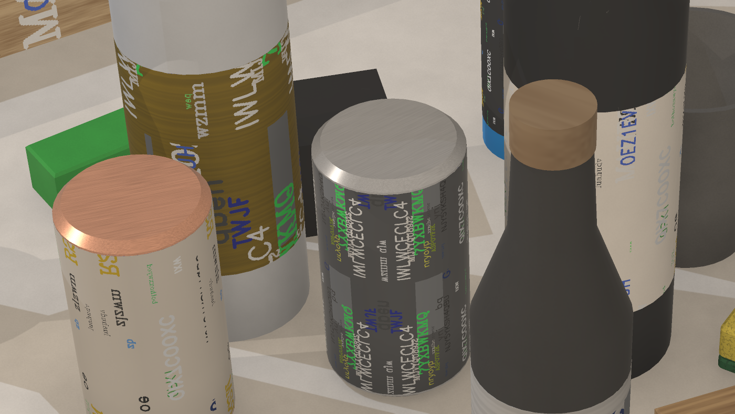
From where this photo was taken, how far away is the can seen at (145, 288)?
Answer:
858 mm.
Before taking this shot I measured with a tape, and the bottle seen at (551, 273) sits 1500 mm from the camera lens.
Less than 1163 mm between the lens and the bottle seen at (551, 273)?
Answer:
No.
